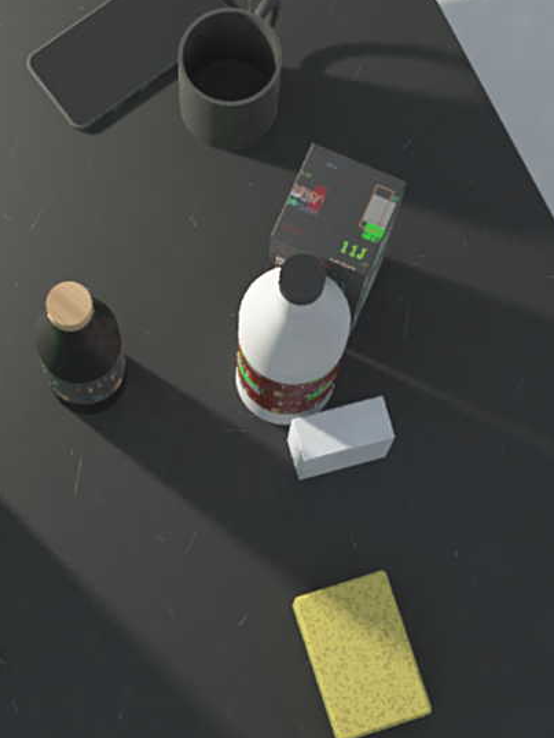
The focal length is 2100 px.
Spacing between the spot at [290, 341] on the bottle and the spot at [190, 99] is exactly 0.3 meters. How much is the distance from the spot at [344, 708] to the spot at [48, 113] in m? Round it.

About 0.6 meters

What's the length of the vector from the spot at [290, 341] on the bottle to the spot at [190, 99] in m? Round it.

0.3 meters

